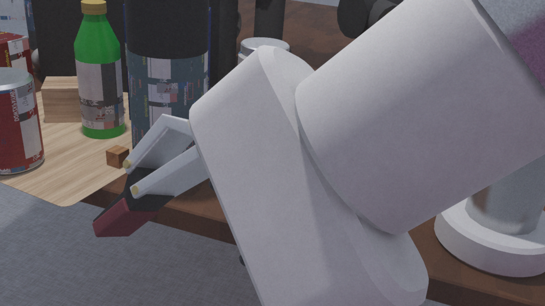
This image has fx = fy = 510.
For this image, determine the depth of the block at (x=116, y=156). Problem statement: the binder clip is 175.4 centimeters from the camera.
~61.6 centimeters

